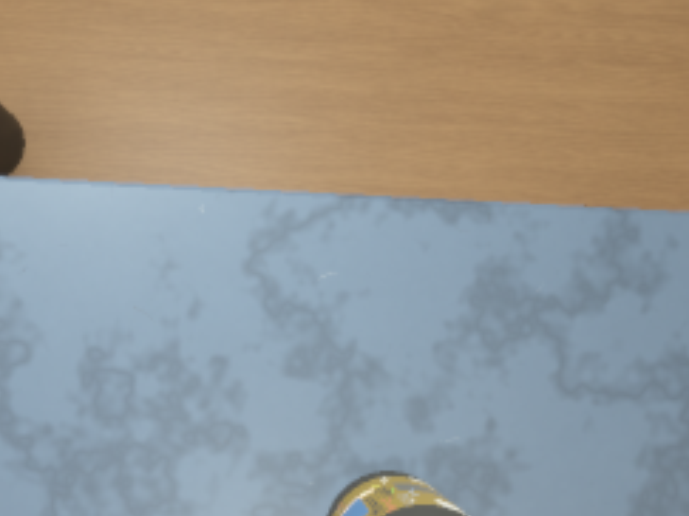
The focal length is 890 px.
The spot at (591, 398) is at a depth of 14.1 in.
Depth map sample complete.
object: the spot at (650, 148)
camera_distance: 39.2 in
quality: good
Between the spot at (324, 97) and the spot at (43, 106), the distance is 11.8 in.
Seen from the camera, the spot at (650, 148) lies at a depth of 39.2 in.
